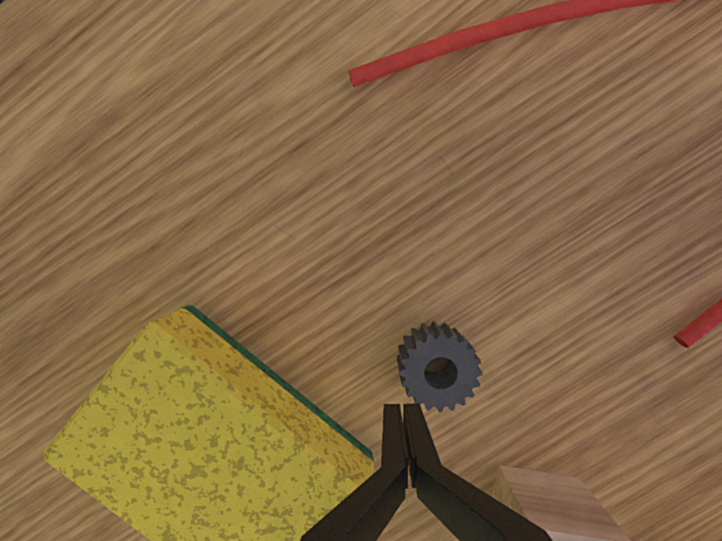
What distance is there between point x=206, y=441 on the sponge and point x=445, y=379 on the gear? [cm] 9.7 cm
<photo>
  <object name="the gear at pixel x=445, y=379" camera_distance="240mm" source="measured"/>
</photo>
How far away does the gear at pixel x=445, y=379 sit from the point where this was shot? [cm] 24 cm
